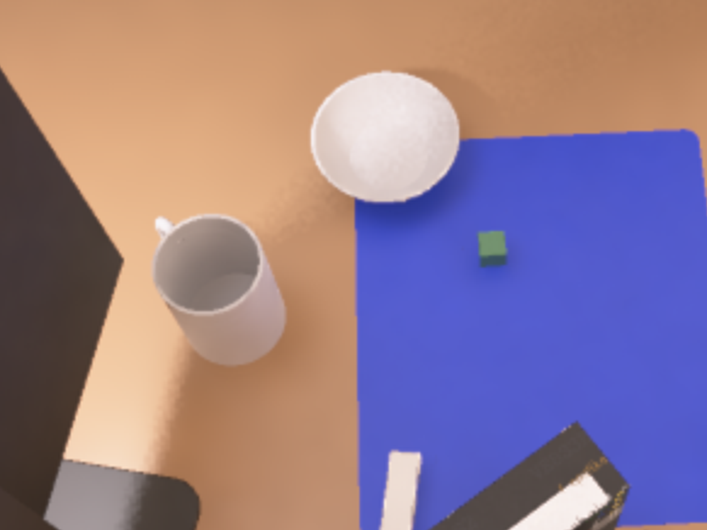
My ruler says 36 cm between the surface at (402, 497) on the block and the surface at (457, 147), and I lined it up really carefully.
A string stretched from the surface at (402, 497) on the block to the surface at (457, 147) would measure 36 cm.
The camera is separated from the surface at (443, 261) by 129.3 cm.
